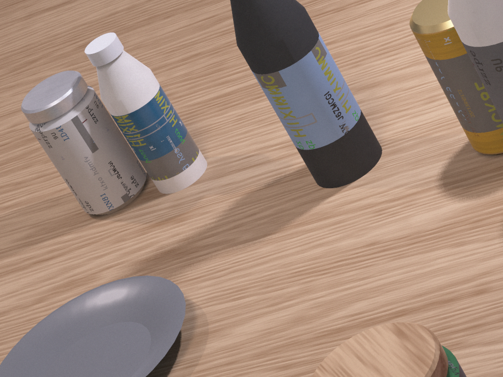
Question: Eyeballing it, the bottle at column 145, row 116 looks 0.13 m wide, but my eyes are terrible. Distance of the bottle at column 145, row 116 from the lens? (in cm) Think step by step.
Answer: Actual span ≈ 4.8 cm
Endpoints: (118, 126), (167, 96)
Span in the image = √((167 - 118)² + (126 - 96)²) = 57 px
Focal length ≈ 1860 px
Depth = focal length · actual span / span in the image = 1860 · 4.8 / 57 = 156.6 cm
